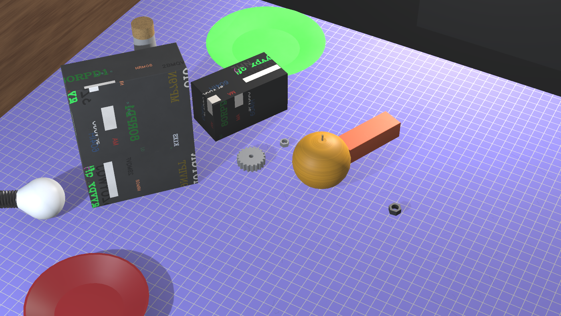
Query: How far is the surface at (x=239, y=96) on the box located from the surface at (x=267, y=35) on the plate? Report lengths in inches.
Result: 10 inches
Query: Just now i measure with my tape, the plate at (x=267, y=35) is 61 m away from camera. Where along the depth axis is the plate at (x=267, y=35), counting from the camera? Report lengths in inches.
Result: Roughly 61.4 inches. The 61 m figure must have the wrong number or unit.
